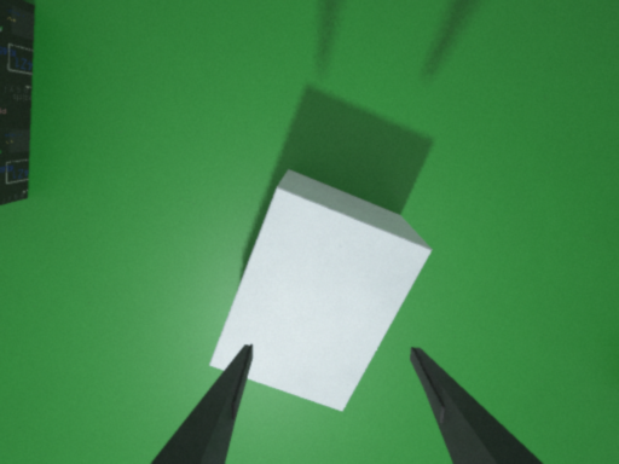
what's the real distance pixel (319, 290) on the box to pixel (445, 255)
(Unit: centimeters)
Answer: Roughly 14.2 centimetres in a straight line.
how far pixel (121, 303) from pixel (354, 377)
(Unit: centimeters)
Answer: 23 centimetres or so.
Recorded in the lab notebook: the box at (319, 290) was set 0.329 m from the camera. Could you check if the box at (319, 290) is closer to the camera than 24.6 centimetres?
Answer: No.
